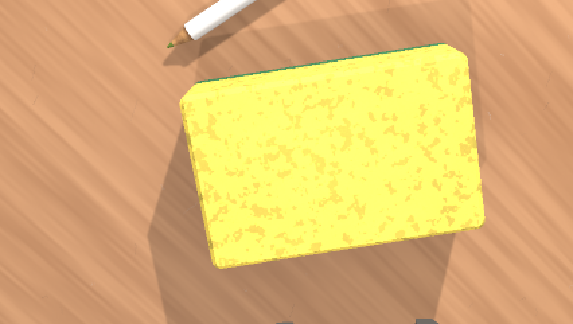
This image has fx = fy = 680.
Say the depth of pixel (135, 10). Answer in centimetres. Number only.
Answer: 29.6
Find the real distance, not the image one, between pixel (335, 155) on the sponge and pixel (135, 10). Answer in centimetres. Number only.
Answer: 10.8
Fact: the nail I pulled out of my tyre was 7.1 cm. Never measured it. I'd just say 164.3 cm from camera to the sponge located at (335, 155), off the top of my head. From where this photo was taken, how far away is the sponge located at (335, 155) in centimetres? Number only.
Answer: 27.4
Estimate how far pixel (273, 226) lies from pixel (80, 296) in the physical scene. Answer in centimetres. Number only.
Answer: 11.3
